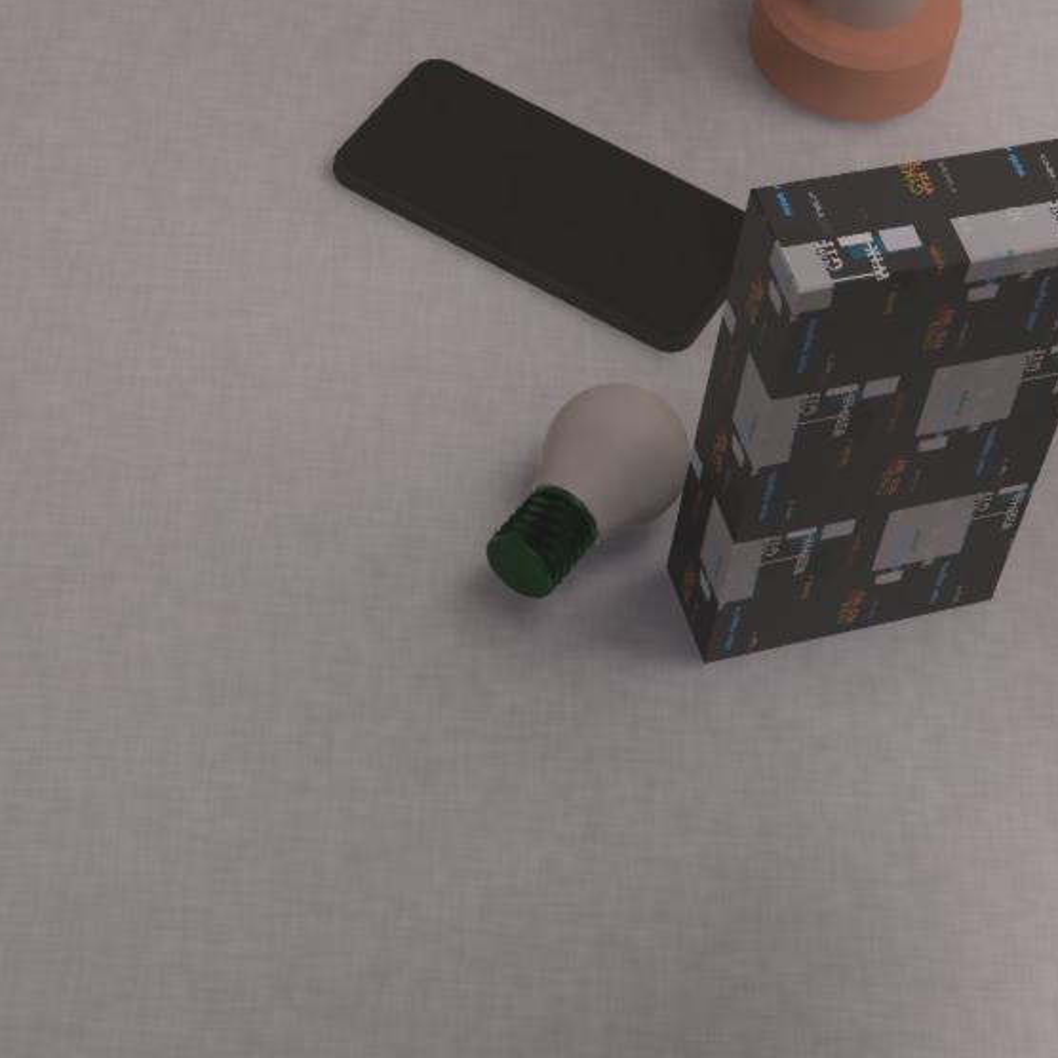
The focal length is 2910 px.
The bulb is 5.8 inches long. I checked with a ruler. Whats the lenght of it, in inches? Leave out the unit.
5.8
